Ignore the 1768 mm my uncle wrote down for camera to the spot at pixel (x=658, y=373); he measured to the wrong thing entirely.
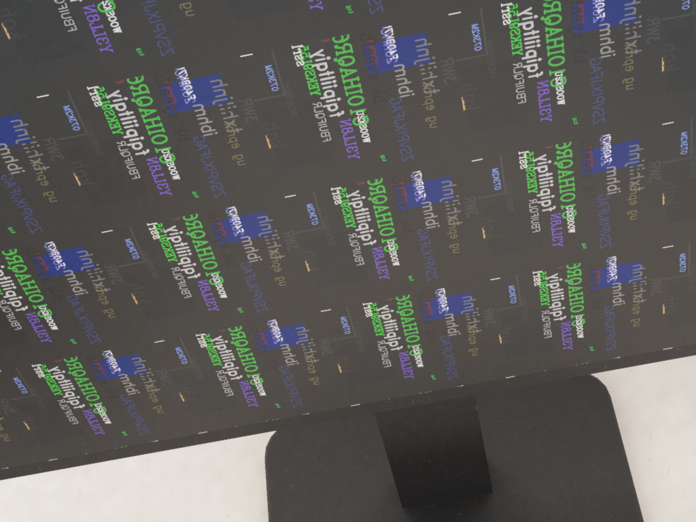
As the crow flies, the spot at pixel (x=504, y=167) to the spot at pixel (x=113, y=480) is 408 mm.
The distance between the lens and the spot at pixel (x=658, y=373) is 867 mm.
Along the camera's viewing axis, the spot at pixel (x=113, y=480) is 889 mm out.
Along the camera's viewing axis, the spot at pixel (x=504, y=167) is 598 mm out.
